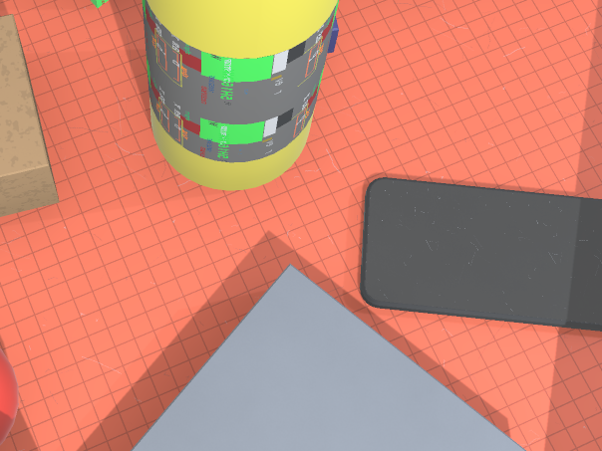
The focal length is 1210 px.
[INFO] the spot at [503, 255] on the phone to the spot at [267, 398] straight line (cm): 15.3
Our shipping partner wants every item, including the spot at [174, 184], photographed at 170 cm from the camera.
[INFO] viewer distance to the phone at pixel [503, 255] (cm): 64
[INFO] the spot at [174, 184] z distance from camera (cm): 64.7
